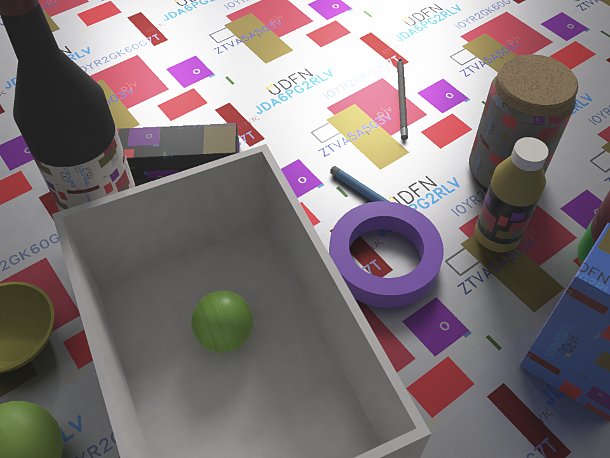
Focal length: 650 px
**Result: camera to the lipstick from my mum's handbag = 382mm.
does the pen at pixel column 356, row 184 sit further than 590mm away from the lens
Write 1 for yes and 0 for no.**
1

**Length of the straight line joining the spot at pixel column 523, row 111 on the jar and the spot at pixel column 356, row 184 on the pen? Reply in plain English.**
192mm or so.

